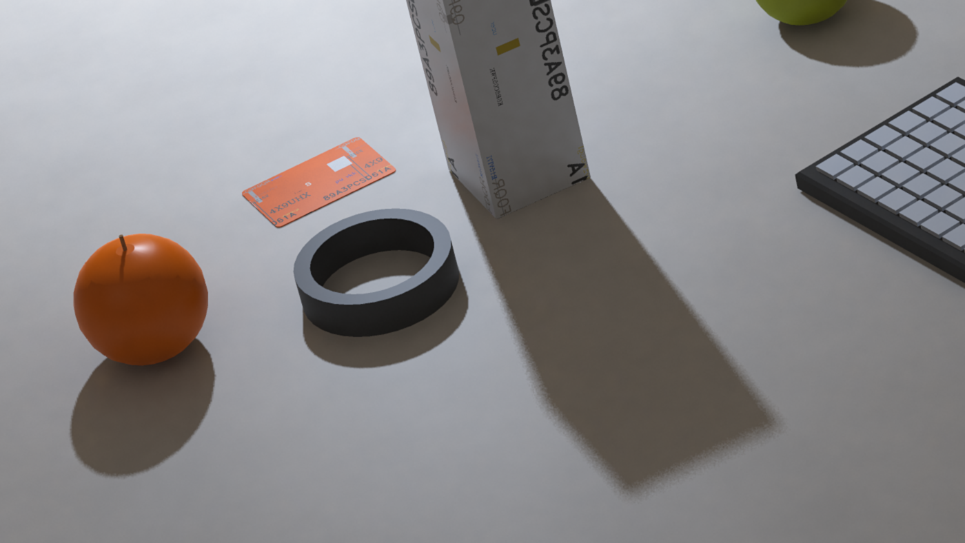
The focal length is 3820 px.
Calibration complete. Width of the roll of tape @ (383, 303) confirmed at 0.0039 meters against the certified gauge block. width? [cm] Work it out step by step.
0.0039 meters can't be right, so I'll go by the picture.
Depth ≈ 226.2 cm
Endpoints: (298, 293), (453, 252)
Span in pixels = sqrt((453 - 298)^2 + (293 - 252)^2) = 160 px
True span = depth * span in pixels / focal length = 226.2 * 160 / 3820 = 9.5 cm
